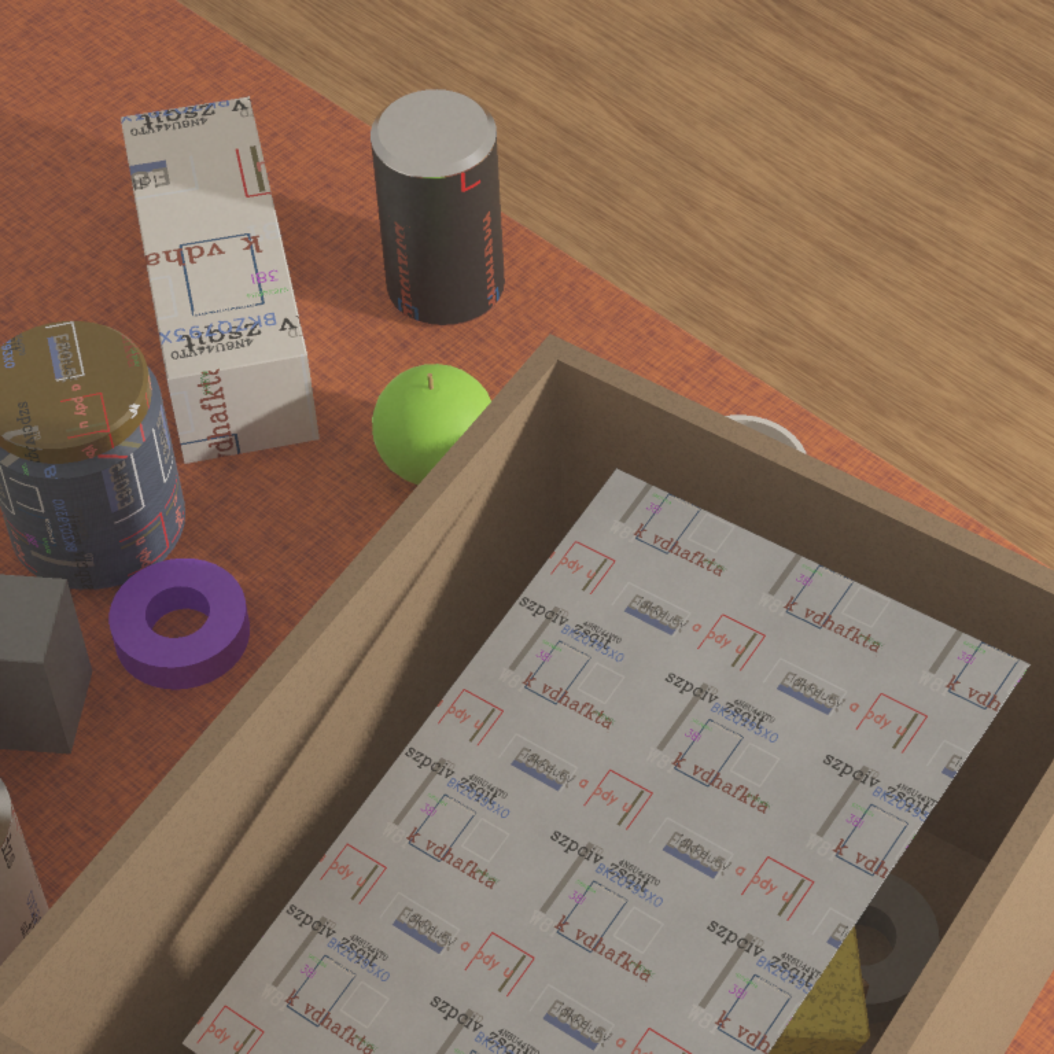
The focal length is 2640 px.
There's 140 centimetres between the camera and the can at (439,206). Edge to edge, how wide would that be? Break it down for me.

Distance from the camera = 140.0 cm (as stated)
Edges: (379, 211), (500, 204)
Size in pixels = √((500 − 379)² + (211 − 204)²) = 121 px
Real size = distance from the camera × size in pixels / focal length = 140.0 × 121 / 2640 = 6.4 cm
